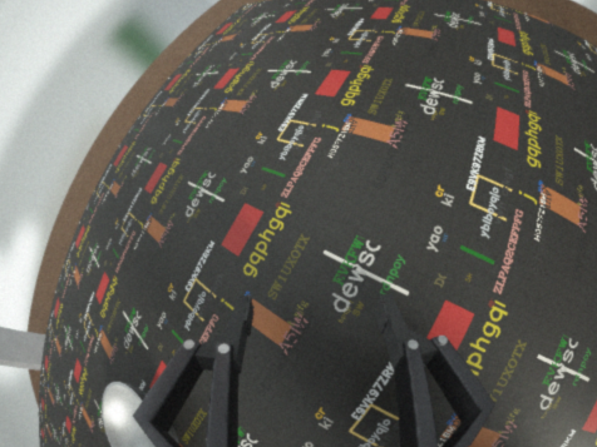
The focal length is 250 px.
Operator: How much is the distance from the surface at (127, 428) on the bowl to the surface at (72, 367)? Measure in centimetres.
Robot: 18.7
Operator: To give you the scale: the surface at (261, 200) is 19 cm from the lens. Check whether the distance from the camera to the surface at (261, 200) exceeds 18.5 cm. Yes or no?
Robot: Yes.
